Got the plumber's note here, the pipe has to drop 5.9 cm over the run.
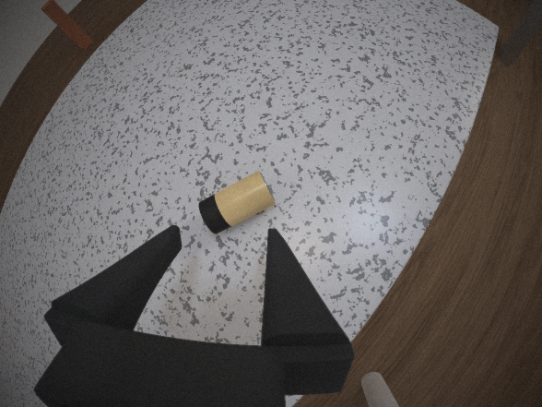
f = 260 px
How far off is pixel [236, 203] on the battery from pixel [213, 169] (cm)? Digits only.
6.6
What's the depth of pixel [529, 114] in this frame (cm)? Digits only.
88
